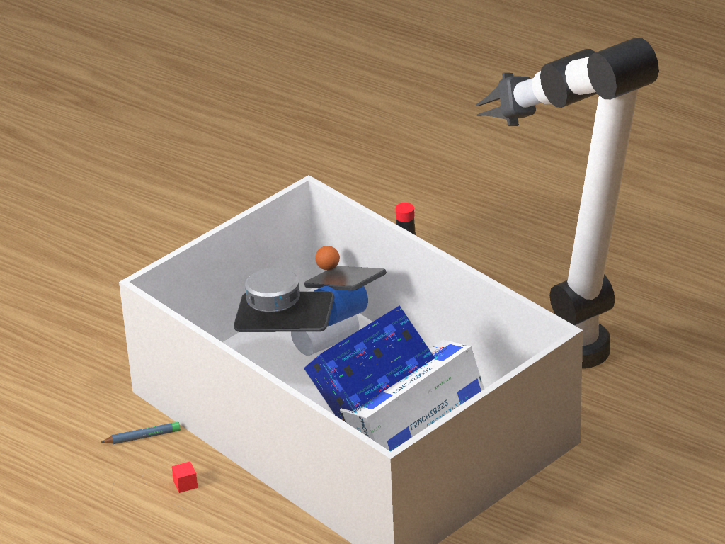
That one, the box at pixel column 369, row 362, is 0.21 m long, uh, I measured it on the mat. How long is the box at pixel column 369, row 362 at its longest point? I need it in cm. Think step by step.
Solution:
Real size: about 21.0 cm (as stated)
So the length is 21.0 cm.
